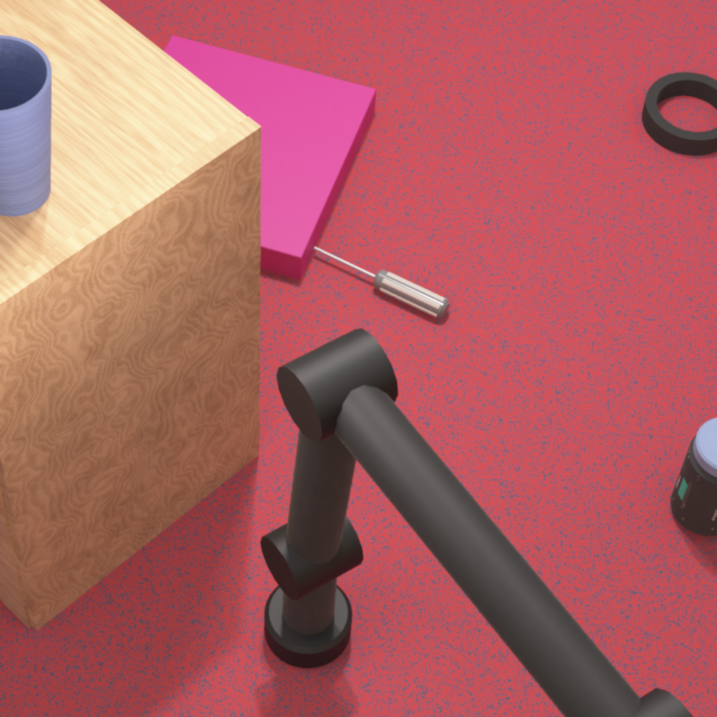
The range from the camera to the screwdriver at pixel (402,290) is 171.4 cm.
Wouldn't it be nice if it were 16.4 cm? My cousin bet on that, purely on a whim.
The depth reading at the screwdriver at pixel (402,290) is 171.4 cm.
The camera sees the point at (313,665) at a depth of 148.5 cm.
